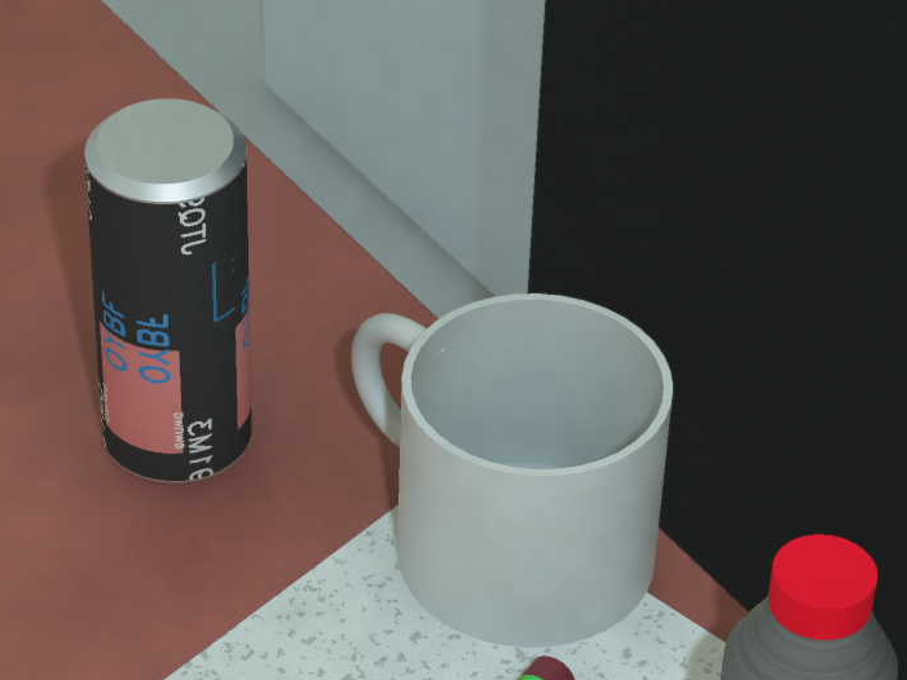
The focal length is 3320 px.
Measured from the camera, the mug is 114 cm away.
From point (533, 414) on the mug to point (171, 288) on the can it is 14 cm.
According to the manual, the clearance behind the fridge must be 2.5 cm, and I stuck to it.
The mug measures 9 cm across.
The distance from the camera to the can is 109 cm.
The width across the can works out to 5 cm.
